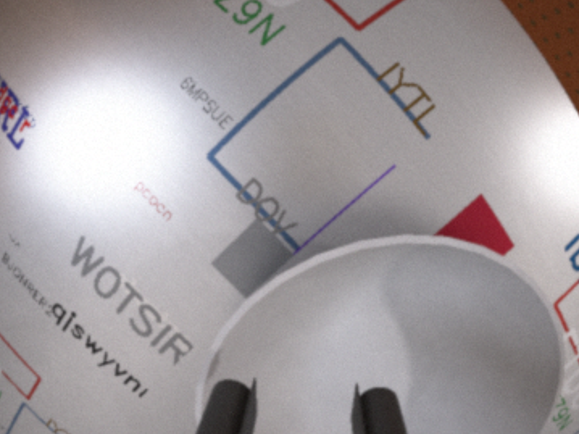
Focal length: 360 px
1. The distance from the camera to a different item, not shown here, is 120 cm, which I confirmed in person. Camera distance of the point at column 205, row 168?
It's 18.6 cm away.
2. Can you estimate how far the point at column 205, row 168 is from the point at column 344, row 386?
Around 14.9 cm.
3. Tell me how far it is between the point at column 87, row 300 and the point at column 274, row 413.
13.8 cm
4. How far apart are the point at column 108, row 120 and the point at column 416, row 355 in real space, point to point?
Close to 22.5 cm.
